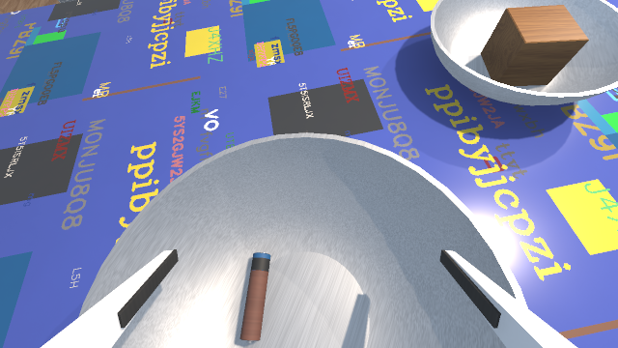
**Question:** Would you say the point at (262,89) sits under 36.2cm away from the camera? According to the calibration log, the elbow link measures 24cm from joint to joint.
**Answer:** Yes.

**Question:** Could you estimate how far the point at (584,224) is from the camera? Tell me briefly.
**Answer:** Its depth is about 16.4cm.

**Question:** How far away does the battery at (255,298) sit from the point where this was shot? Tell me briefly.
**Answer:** 14.4cm.

